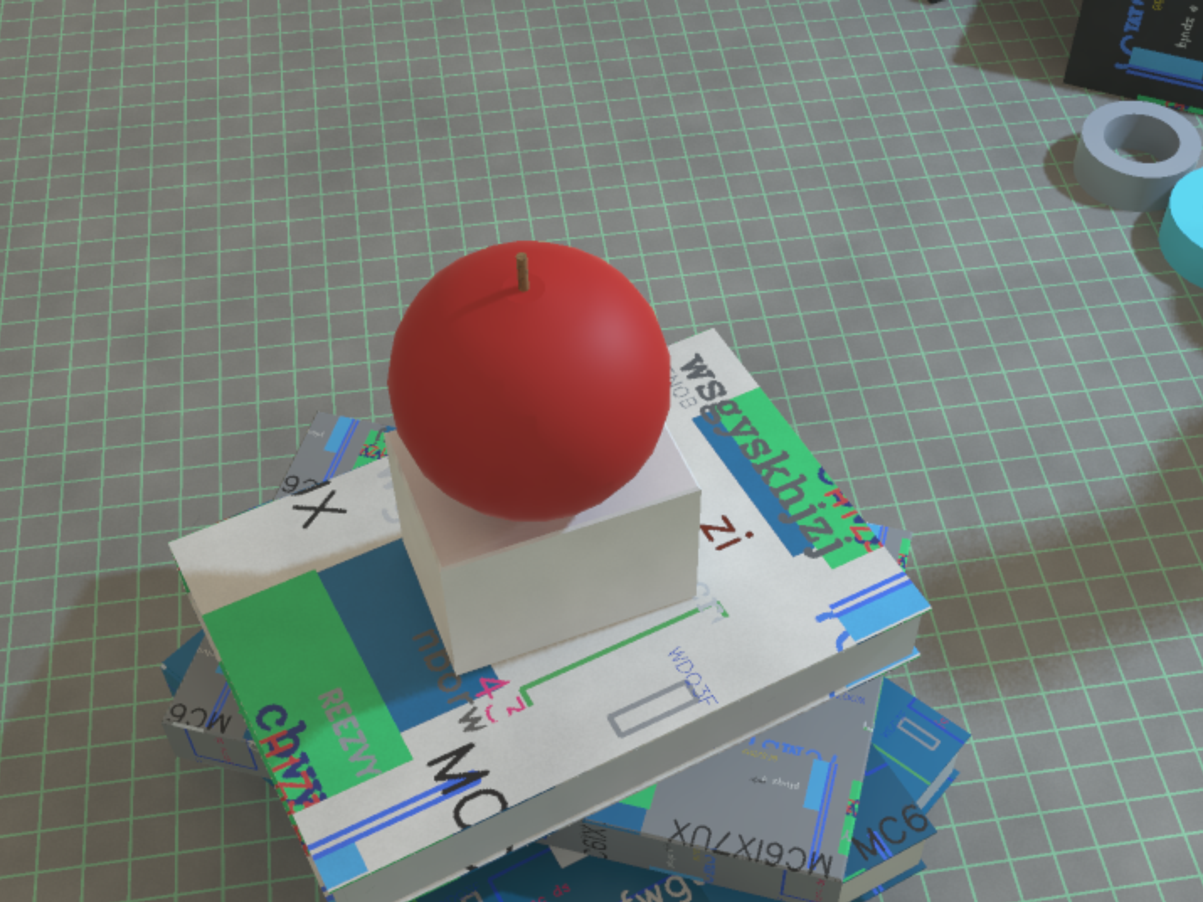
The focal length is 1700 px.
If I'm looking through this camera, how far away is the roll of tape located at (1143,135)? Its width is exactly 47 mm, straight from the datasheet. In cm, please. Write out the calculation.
True size ≈ 4.7 cm (from the question)
Edge pixels: (1080, 137), (1187, 173)
Size in the image = √((1187 - 1080)² + (173 - 137)²) = 113 px
Distance from the camera = focal length × true size / size in the image = 1700 × 4.7 / 113 = 70.7 cm
